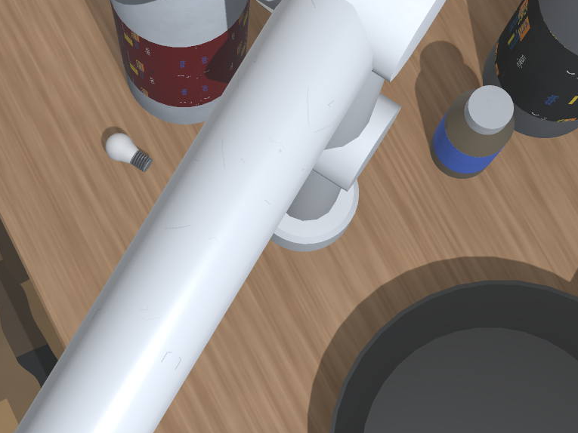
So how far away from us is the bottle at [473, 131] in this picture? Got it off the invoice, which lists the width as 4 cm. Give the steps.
Actual span ≈ 4.0 cm (given)
Opposite edges: (446, 113), (501, 149)
Span in pixels = √((501 - 446)² + (149 - 113)²) = 66 px
Focal length ≈ 1200 px
Depth = focal length × actual span / span in pixels = 1200 × 4.0 / 66 = 72.7 cm
